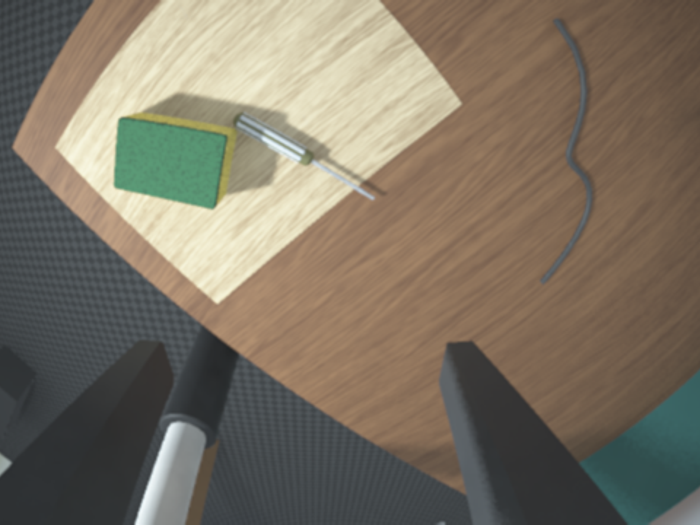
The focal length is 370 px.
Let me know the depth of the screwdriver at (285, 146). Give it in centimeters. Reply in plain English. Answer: Seen from the camera, the screwdriver at (285, 146) lies at a depth of 30 cm.
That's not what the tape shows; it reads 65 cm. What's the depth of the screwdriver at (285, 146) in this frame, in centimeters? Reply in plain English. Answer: The screwdriver at (285, 146) has a depth from the camera of 65 cm.
